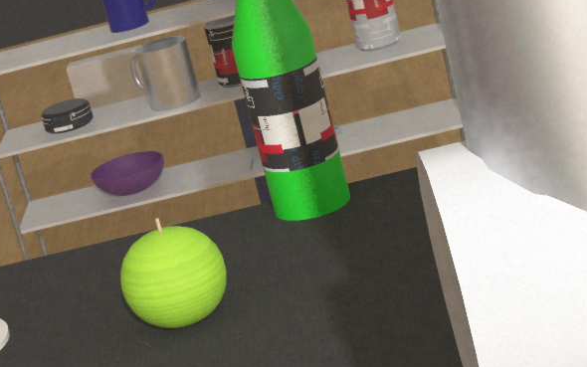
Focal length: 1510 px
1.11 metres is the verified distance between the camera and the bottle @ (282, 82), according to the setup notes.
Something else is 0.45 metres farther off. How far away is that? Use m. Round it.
That would be 1.56 metres.
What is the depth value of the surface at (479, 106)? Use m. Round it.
The z-distance from the camera to the surface at (479, 106) is 0.52 metres.
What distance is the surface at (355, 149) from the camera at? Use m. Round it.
The surface at (355, 149) has a depth from the camera of 2.51 metres.
